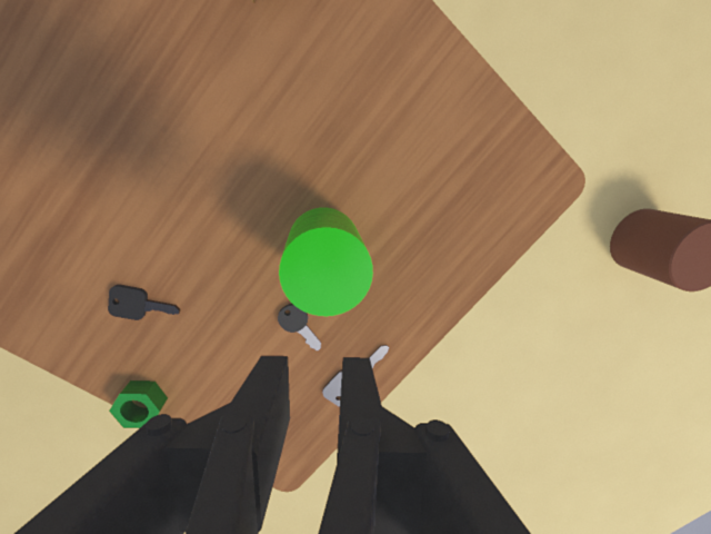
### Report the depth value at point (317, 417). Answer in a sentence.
The depth of point (317, 417) is 25.3 centimetres.

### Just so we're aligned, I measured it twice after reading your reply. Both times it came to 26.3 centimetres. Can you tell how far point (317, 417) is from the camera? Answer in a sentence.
The distance between the lens and point (317, 417) is 26.3 centimetres.

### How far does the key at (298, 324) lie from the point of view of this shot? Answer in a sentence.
The range from the camera to the key at (298, 324) is 23.4 centimetres.

